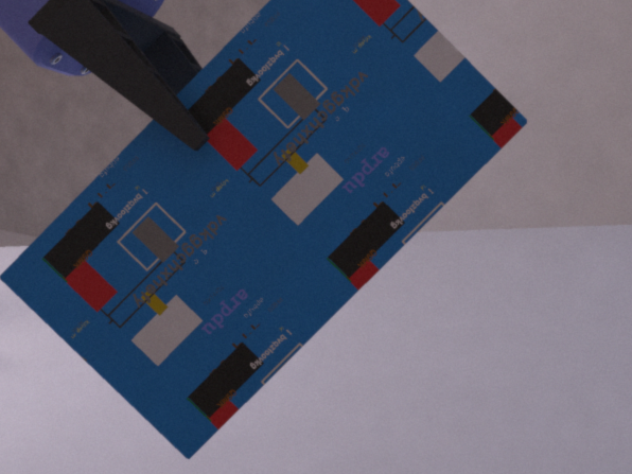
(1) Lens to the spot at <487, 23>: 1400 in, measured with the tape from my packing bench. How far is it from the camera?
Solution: I think there's been a mix-up: it looks like 77.4 in, not 1400 in.
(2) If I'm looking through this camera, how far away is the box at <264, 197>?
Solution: 22.6 in.
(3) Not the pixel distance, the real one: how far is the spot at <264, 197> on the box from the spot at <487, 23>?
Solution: 56.3 in.
